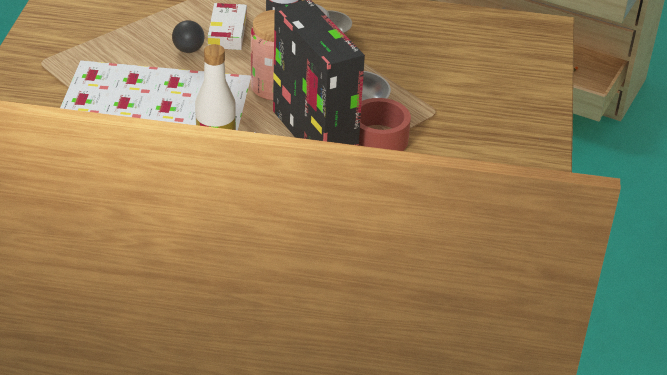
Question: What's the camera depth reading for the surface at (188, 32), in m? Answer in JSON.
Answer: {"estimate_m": 2.26}

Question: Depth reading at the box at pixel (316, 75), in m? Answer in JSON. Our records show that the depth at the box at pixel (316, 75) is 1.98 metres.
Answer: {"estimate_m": 1.98}

